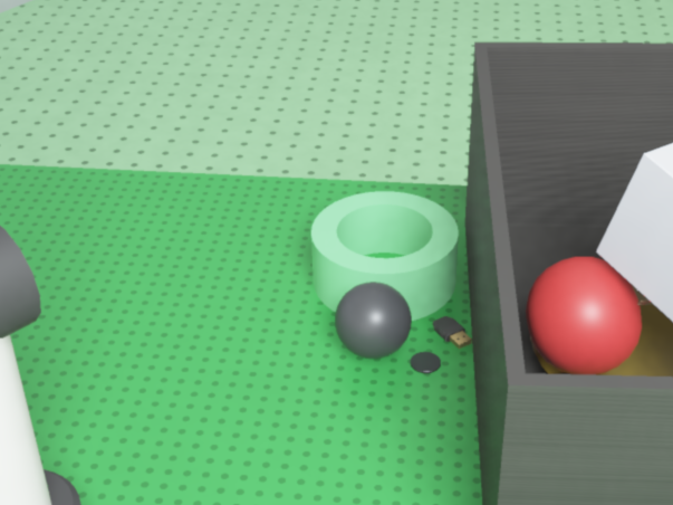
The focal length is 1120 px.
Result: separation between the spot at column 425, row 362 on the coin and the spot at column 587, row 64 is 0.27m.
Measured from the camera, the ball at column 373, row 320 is 0.801m away.
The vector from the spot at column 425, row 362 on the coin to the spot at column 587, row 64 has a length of 0.27m.
